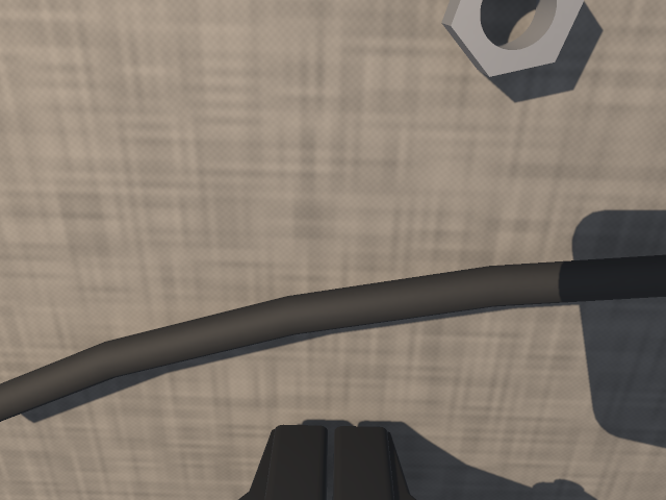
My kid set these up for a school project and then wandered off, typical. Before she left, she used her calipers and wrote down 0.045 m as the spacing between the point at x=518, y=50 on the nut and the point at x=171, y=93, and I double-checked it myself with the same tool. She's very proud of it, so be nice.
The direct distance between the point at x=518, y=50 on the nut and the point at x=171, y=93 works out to 0.045 m.
